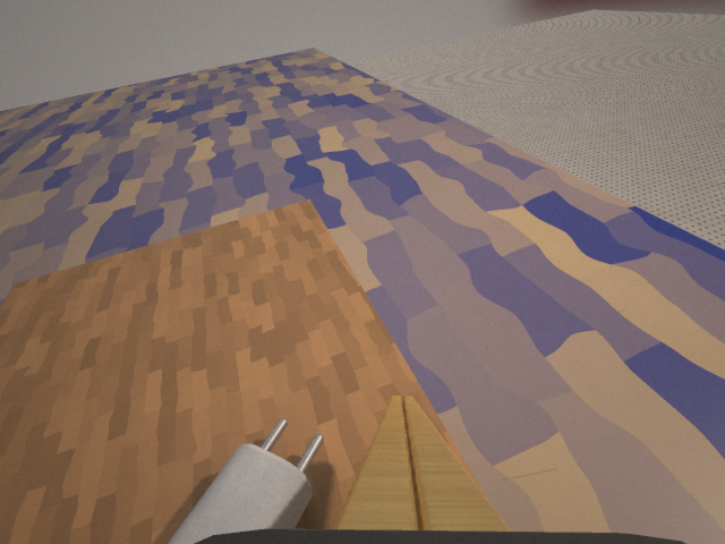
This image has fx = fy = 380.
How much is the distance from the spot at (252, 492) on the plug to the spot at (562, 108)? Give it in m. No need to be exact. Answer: 2.6 meters.
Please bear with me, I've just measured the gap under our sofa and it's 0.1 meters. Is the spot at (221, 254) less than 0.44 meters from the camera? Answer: Yep.
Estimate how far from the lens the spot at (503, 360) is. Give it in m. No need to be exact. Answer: 0.2 meters.
